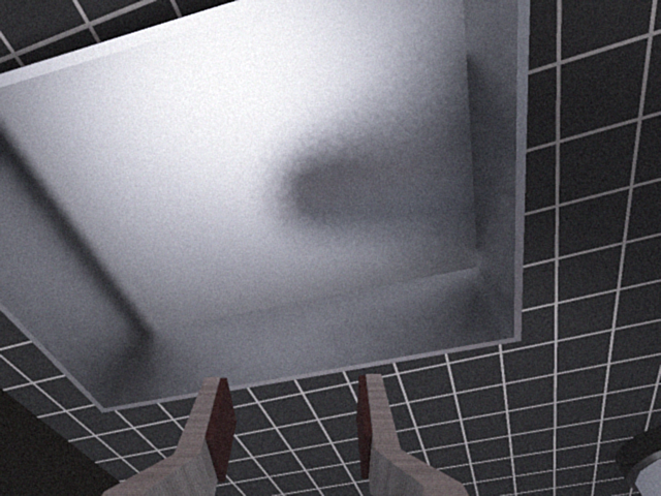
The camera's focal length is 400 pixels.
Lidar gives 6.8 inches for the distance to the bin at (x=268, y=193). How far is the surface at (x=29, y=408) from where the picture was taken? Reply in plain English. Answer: The distance between the lens and the surface at (x=29, y=408) is 10.4 inches.
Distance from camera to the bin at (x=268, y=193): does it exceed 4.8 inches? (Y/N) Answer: Y
